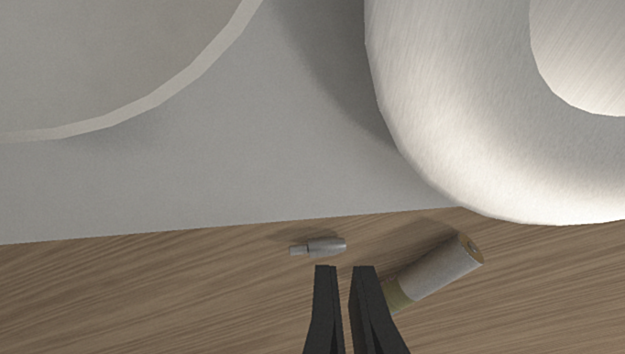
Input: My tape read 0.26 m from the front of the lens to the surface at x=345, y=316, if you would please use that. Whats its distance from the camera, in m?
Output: 0.26 m
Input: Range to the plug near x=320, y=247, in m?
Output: ~0.178 m
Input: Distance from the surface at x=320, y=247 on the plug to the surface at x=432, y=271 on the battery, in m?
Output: ~0.067 m
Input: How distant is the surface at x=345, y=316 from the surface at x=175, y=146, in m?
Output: ~0.19 m
